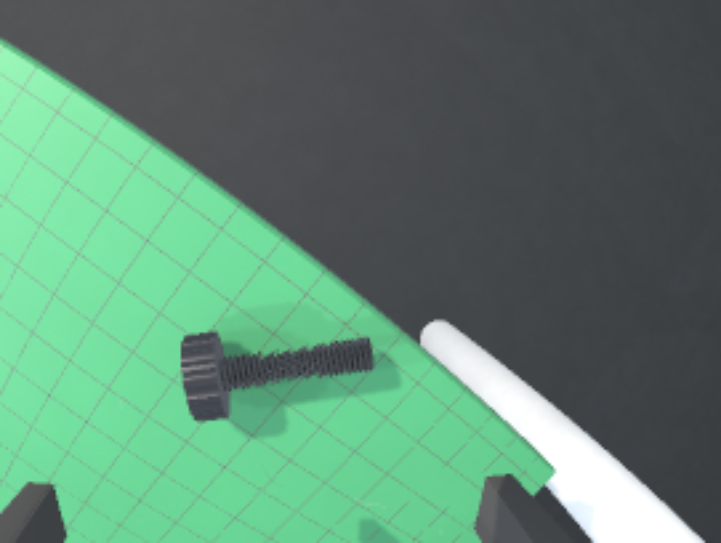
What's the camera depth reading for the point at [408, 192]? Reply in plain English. The camera is separated from the point at [408, 192] by 1073 mm.
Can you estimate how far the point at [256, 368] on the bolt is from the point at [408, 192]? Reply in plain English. Straight-line distance, the point at [256, 368] on the bolt to the point at [408, 192]: 918 mm.
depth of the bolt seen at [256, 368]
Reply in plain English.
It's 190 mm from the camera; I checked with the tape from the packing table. The depth at the bolt seen at [256, 368] is 190 mm.
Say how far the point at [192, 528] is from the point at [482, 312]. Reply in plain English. Measured in 3D, the distance from the point at [192, 528] to the point at [482, 312] is 988 mm.
